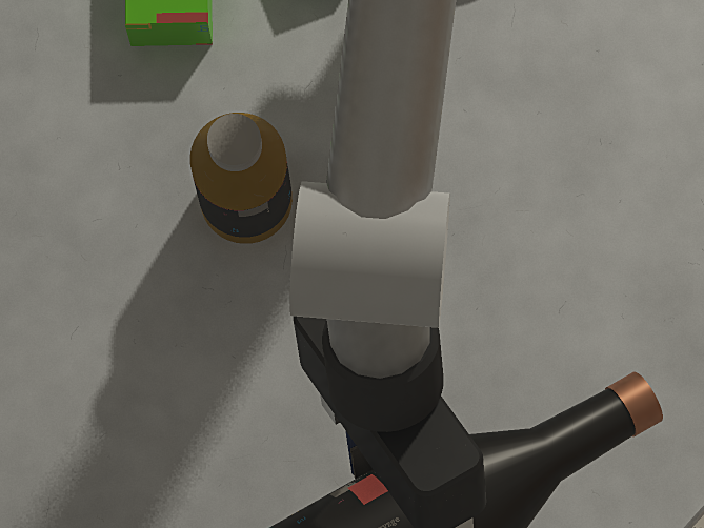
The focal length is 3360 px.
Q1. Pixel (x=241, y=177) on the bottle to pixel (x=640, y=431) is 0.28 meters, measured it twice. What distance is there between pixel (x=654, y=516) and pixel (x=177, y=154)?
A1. 0.36 meters

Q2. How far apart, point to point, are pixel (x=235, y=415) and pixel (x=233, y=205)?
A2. 0.13 meters

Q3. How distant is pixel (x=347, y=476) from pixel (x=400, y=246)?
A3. 0.48 meters

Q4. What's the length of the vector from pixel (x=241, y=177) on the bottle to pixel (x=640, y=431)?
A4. 0.28 meters

